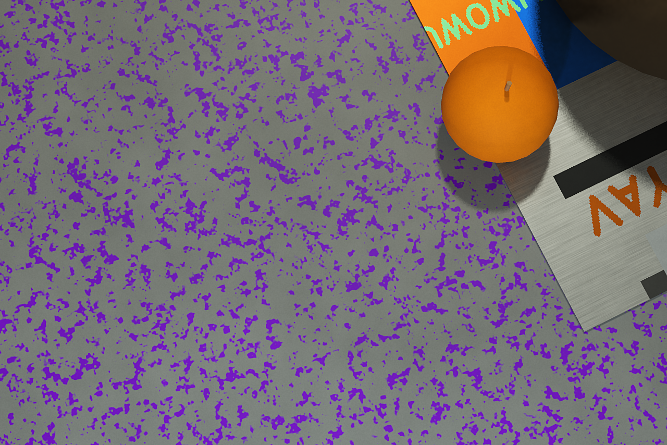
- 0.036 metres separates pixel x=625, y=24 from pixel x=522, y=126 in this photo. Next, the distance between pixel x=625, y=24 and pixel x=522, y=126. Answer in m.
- It comes to 0.036 metres.
